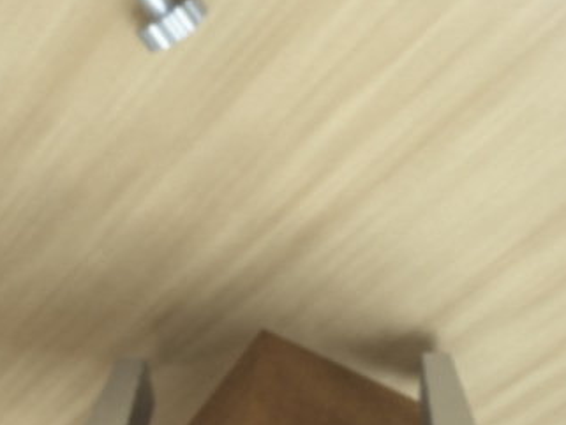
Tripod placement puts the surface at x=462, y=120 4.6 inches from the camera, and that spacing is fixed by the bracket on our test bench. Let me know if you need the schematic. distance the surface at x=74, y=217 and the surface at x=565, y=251 3.4 inches
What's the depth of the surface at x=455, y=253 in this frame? 5.2 inches
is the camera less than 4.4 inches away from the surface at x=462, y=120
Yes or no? no
